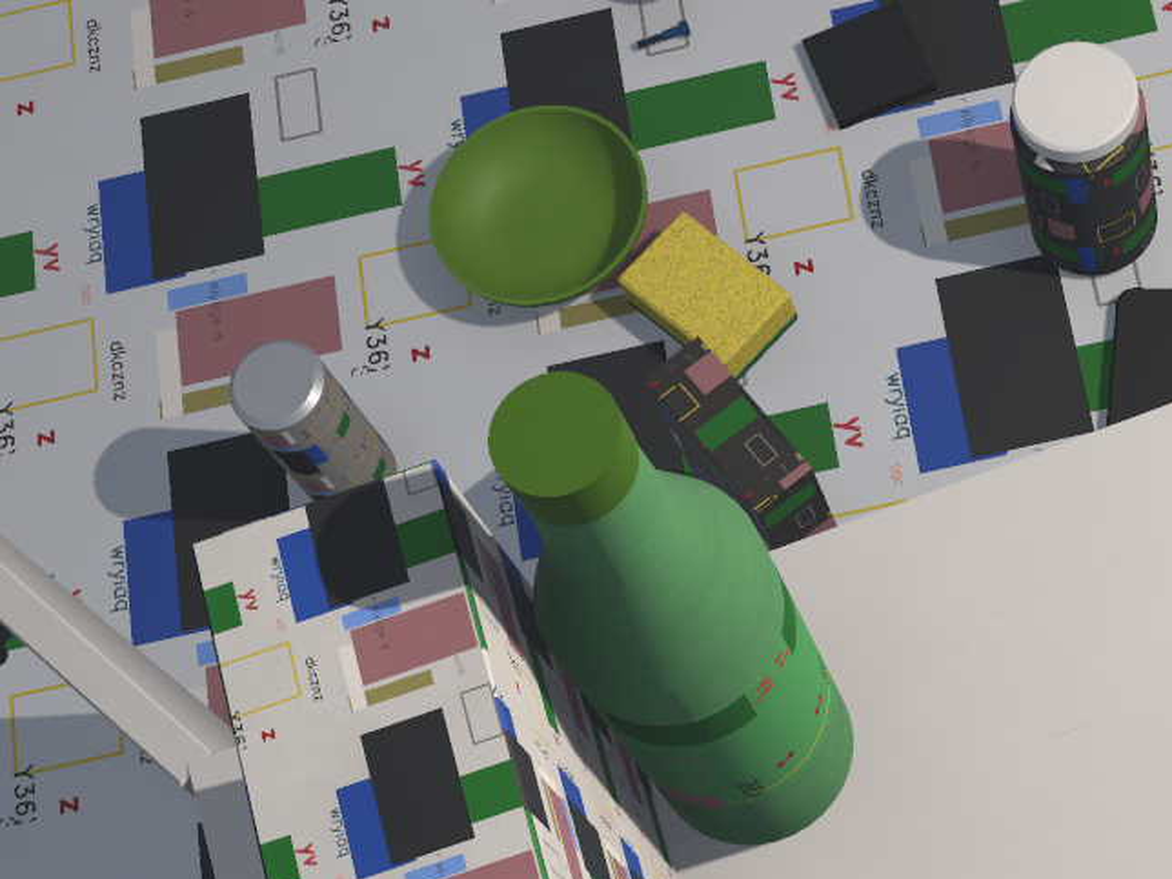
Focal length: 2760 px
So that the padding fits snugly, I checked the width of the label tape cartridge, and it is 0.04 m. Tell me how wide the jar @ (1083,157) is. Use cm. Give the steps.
Depth ~ 146.4 cm
Edges: (1018, 166), (1148, 151)
Size in the image = sqrt((1148 - 1018)**2 + (166 - 151)**2) = 131 px
True size = depth * size in the image / focal length = 146.4 * 131 / 2760 = 6.9 cm
